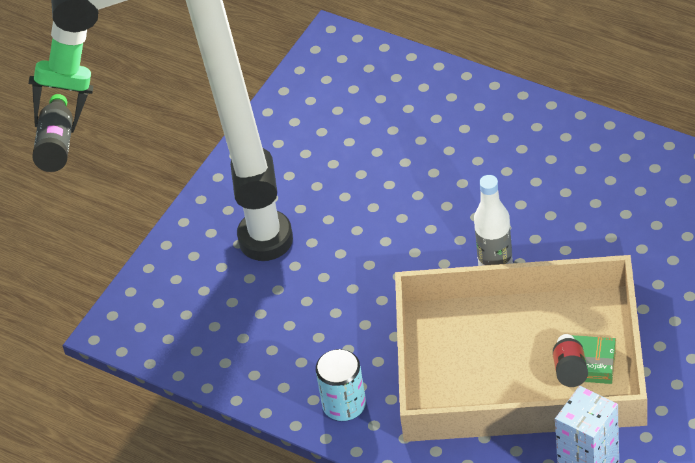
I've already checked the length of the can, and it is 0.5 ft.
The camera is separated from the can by 16 ft.
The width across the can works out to 0.3 ft.
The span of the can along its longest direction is 0.5 ft.
